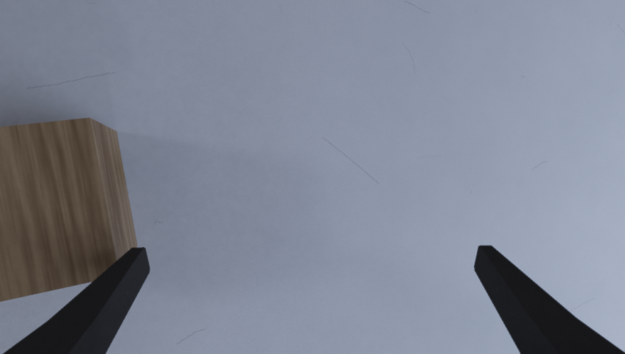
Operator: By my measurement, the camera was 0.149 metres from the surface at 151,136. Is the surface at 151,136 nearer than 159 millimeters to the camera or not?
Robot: Yes.
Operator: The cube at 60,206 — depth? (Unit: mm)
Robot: 103
